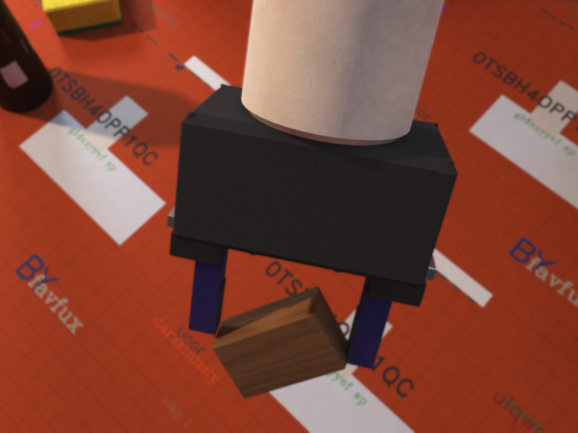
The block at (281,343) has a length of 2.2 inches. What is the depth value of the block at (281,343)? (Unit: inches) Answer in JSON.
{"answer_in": 9.7}
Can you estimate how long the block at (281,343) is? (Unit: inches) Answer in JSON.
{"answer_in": 2.2}
